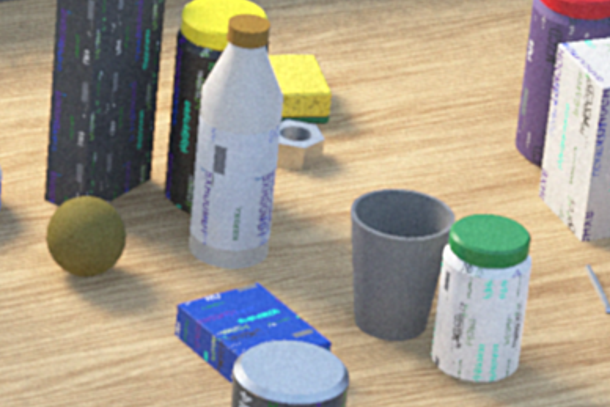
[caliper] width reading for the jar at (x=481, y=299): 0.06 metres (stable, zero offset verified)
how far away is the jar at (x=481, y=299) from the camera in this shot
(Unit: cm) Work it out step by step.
Actual size ≈ 6.0 cm (given)
Edge pixels: (439, 293), (526, 304)
Size in the image = sqrt((526 - 439)^2 + (304 - 293)^2) = 88 px
Focal length ≈ 4060 px
Depth = focal length * actual size / size in the image = 4060 * 6.0 / 88 = 276.8 cm
